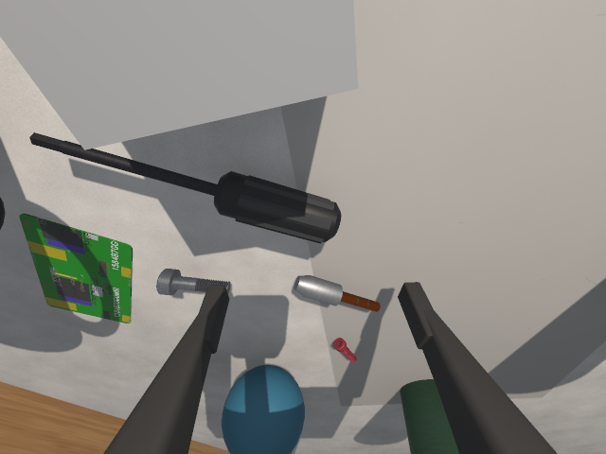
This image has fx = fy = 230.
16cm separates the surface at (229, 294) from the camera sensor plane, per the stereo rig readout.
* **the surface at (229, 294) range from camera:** 16cm
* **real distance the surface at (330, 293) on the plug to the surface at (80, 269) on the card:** 15.5cm
